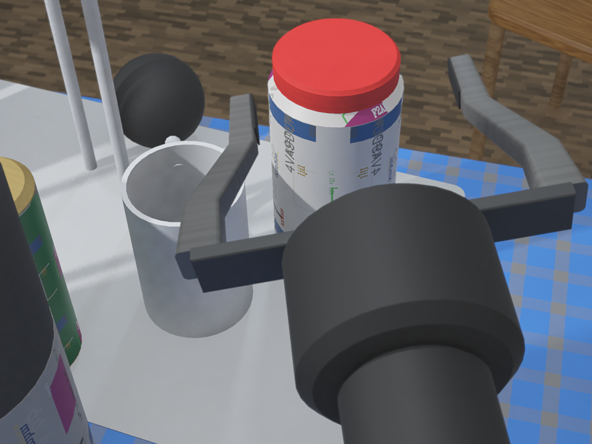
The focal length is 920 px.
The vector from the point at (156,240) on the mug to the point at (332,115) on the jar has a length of 114 millimeters.
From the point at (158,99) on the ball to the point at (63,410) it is 291 millimeters.
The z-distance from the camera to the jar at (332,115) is 474 millimeters.
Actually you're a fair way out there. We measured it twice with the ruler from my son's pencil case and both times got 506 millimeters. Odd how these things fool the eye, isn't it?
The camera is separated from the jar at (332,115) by 506 millimeters.
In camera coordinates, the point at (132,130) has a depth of 672 millimeters.
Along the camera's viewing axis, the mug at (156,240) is 522 millimeters out.
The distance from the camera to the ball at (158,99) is 658 millimeters.
